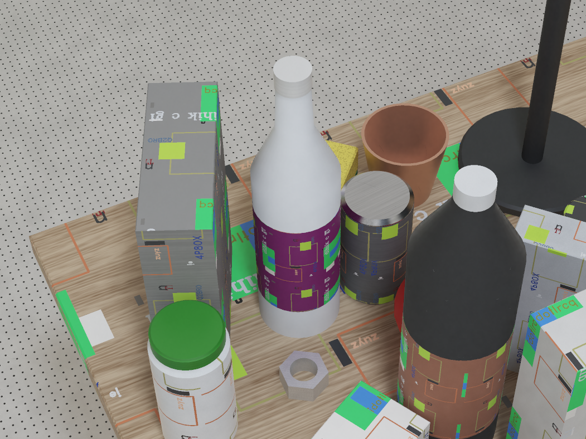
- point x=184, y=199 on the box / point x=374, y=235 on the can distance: 0.204 metres.
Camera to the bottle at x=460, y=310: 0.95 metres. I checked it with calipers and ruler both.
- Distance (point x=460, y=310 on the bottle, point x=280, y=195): 0.195 metres.
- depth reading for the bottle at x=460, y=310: 0.95 metres.
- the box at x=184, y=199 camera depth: 1.02 metres.
